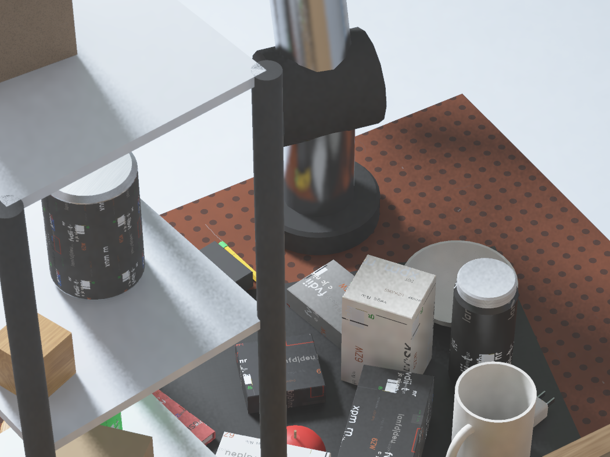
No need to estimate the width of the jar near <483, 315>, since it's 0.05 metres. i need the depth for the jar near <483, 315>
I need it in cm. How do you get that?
Real size = 5.0 cm (from the question)
Edges: (451, 320), (514, 324)
Apparent size = sqrt((514 - 451)^2 + (324 - 320)^2) = 63 px
Focal length: about 2130 px
Distance from the camera = focal length * real size / apparent size = 2130 * 5.0 / 63 = 169.0 cm
